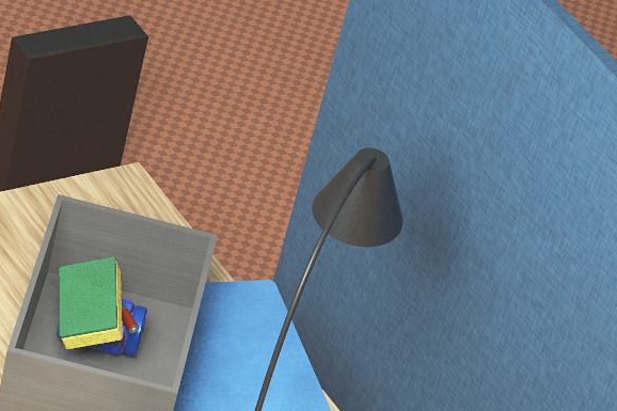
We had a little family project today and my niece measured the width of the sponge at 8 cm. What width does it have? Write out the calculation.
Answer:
Physical span = 8.0 cm (as stated)
So the width is 8.0 cm.
